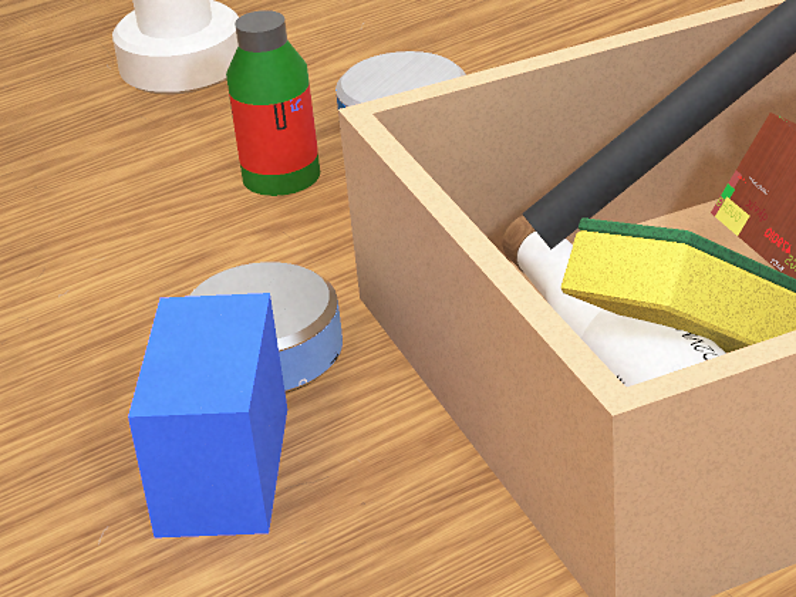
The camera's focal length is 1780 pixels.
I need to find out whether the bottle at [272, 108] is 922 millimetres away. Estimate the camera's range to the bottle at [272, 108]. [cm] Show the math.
Physical size ≈ 11.2 cm
Endpoints: (258, 12), (284, 194)
Apparent size = sqrt((284 - 258)^2 + (194 - 12)^2) = 184 px
Depth = focal length * physical size / apparent size = 1780 * 11.2 / 184 = 108.3 cm
